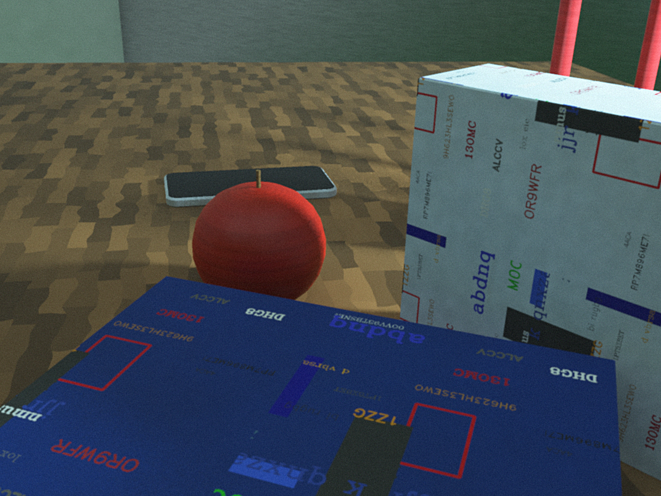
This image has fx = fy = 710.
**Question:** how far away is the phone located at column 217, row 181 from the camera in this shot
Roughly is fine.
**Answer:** The range from the camera to the phone located at column 217, row 181 is 61 cm.

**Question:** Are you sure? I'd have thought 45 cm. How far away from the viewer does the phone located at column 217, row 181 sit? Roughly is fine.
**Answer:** The camera is separated from the phone located at column 217, row 181 by 61 cm.

